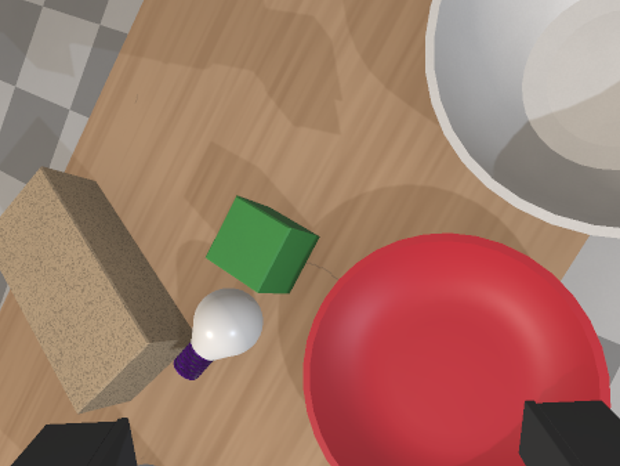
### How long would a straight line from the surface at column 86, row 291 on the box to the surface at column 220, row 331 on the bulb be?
Roughly 7.1 centimetres.

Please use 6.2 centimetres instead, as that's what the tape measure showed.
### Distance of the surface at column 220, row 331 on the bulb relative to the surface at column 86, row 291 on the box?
6.2 centimetres, going by the figure you gave.

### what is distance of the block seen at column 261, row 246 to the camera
That's 17.1 centimetres.

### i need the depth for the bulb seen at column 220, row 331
17.4 centimetres from the camera.

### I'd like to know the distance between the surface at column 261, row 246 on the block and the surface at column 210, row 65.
It comes to 9.7 centimetres.

